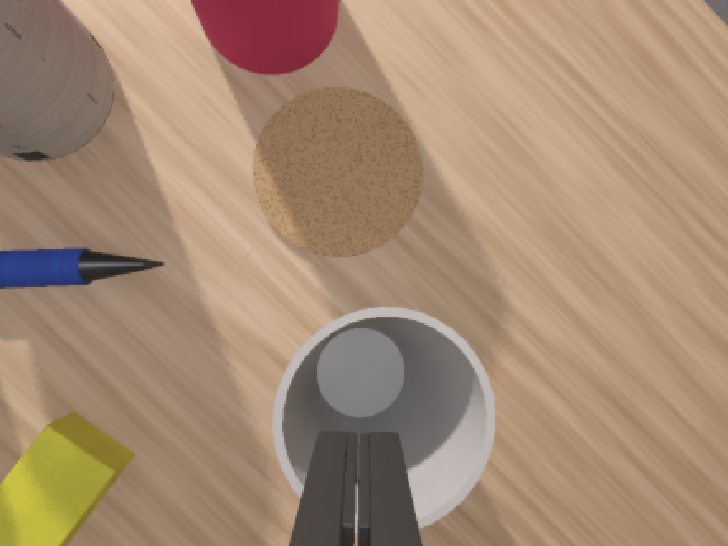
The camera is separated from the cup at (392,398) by 23 cm.
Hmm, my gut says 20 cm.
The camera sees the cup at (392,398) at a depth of 23 cm.
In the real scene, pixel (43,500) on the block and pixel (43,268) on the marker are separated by 10 cm, point to point.
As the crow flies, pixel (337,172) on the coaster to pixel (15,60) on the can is 13.3 cm.
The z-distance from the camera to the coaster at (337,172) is 23.1 cm.
